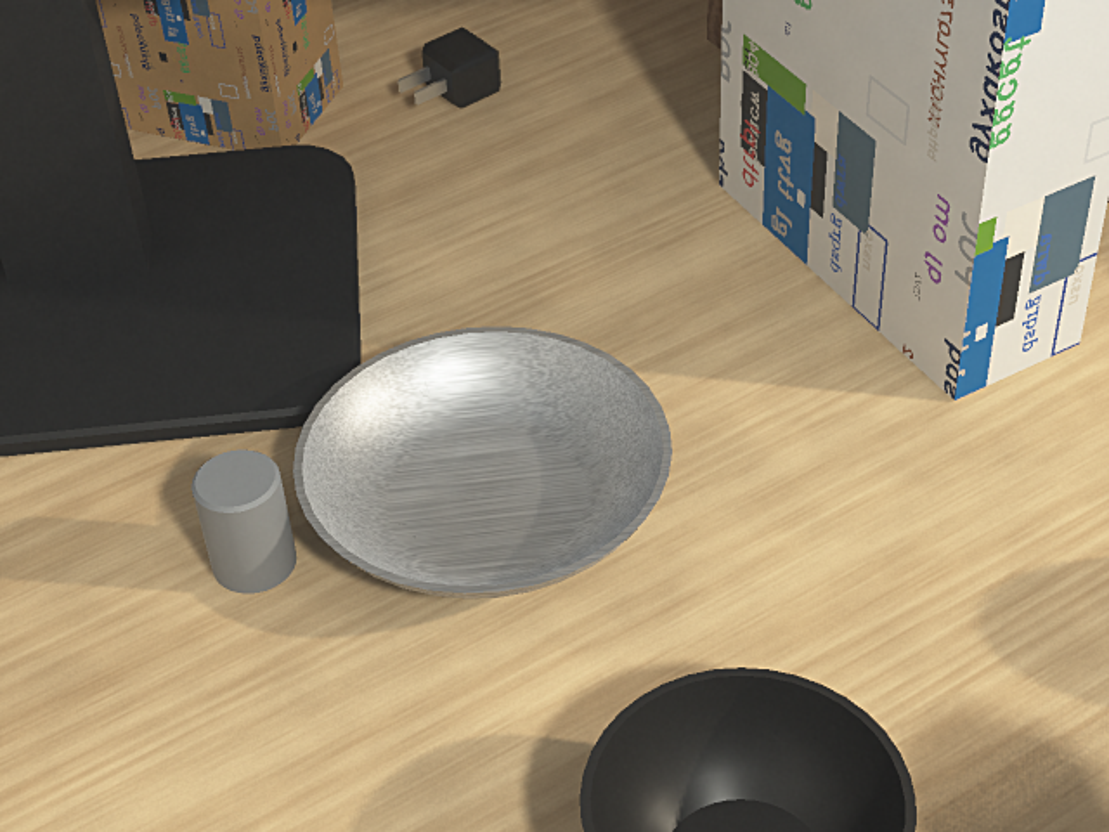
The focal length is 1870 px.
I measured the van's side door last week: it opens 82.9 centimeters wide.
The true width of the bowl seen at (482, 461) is 12.7 centimeters.
